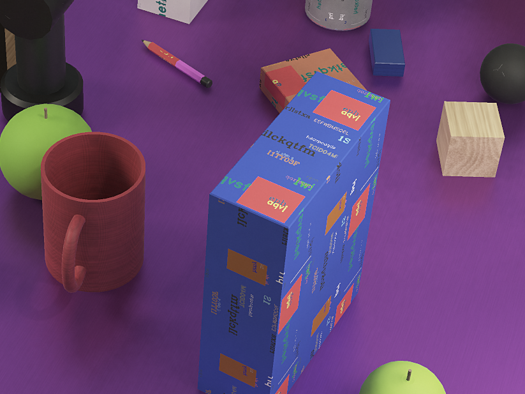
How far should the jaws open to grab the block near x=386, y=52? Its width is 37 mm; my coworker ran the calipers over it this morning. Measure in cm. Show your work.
Actual size = 3.7 cm (as stated)
So the width is 3.7 cm.
